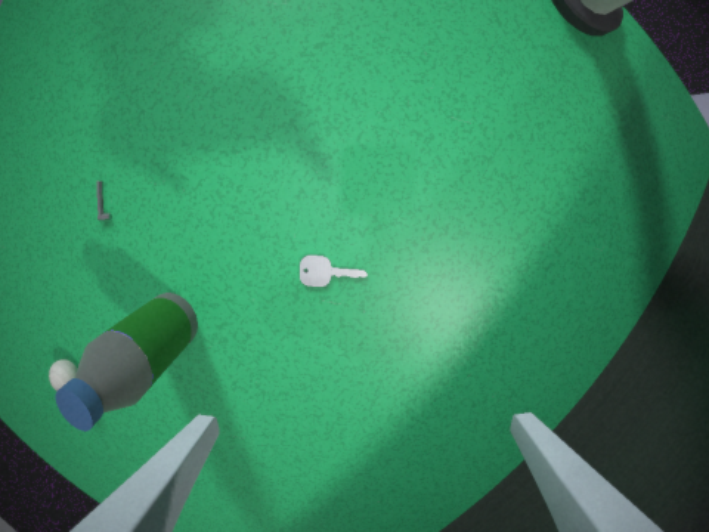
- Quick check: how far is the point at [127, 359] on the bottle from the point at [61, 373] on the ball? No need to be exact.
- 20 centimetres.
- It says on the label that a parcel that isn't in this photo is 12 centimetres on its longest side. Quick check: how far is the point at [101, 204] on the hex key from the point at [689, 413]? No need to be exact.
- 57 centimetres.
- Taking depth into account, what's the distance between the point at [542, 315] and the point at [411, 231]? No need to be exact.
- 16 centimetres.
